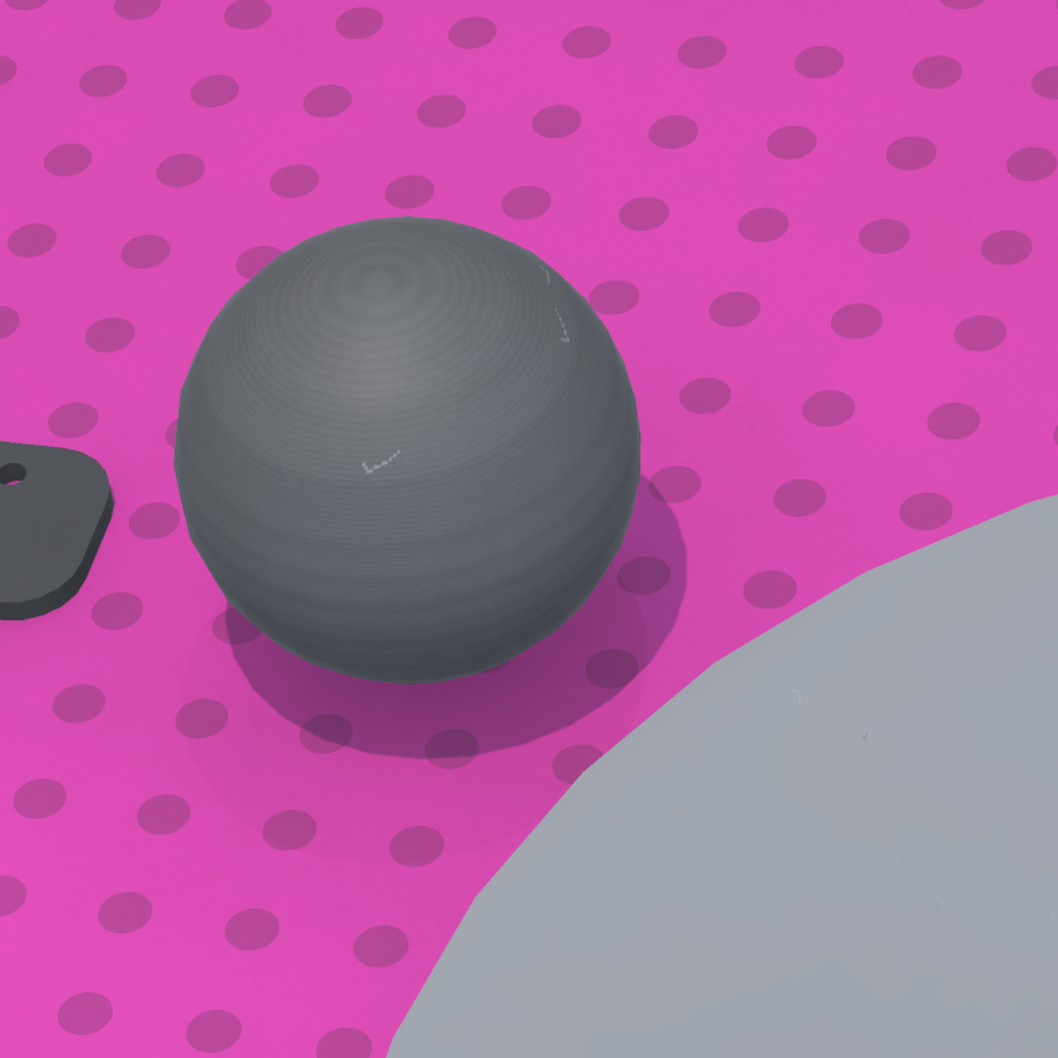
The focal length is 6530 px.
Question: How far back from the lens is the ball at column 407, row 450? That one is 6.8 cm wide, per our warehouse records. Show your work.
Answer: True size = 6.8 cm (your figure)
Edge pixels: (210, 570), (605, 328)
Size in pixels = sqrt((605 - 210)**2 + (570 - 328)**2) = 463 px
Distance from the camera = focal length * true size / size in pixels = 6530 * 6.8 / 463 = 95.9 cm
